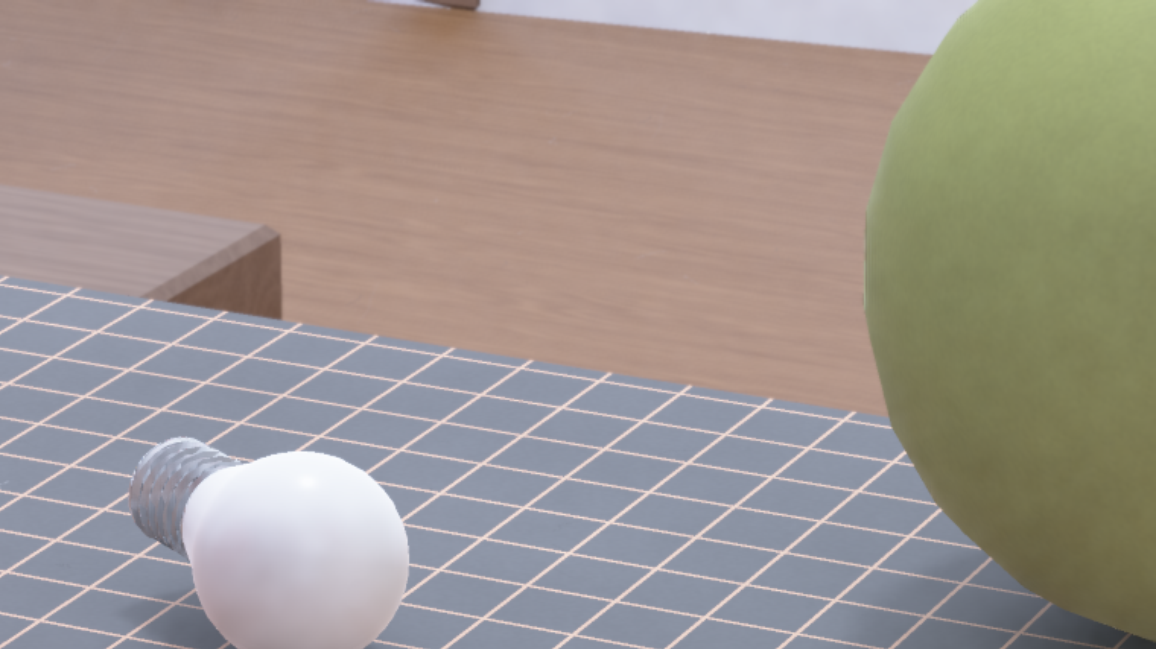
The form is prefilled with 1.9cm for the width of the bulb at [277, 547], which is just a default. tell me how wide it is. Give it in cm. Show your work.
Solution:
Depth ≈ 54.3 cm
Opposite edges: (197, 594), (359, 470)
Apparent size = √((359 - 197)² + (594 - 470)²) = 204 px
Focal length ≈ 5290 px
Physical size = depth · apparent size / focal length = 54.3 · 204 / 5290 = 2.1 cm
